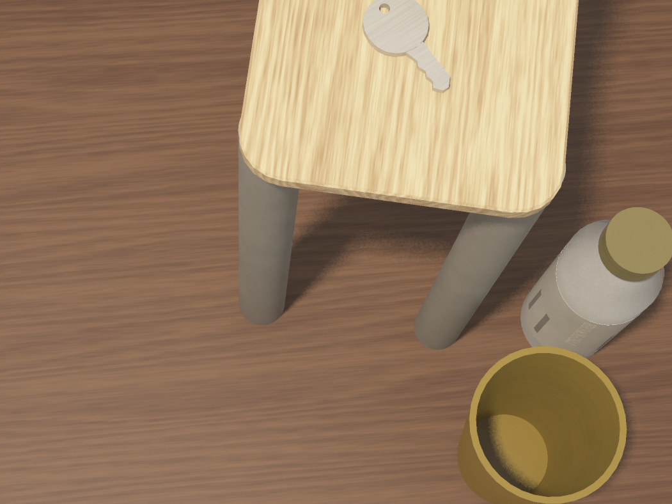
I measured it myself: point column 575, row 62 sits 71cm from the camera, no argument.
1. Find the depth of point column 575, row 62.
71cm
